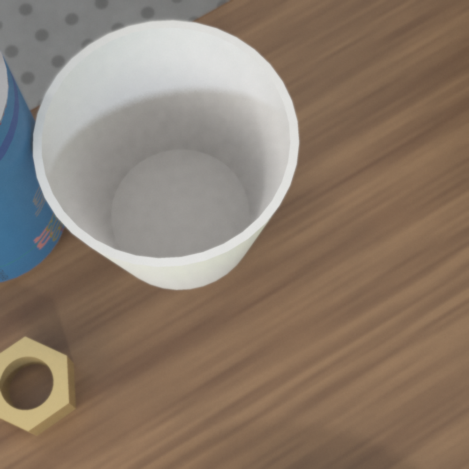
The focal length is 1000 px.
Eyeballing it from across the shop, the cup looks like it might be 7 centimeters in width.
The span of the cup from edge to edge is 9 centimeters.
